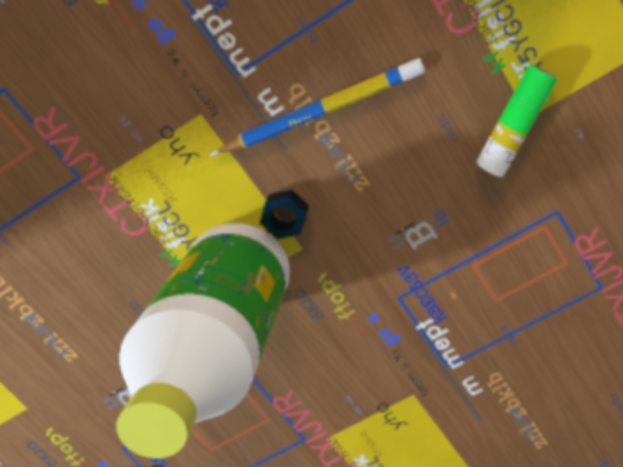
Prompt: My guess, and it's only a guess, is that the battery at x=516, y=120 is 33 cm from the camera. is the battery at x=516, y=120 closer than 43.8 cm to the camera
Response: yep

